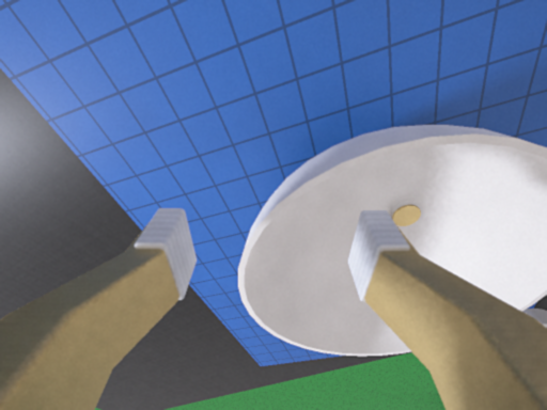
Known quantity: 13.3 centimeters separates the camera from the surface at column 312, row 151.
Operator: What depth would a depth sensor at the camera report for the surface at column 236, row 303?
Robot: 22.1 centimeters.
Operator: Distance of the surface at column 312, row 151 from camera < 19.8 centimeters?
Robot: Yes.
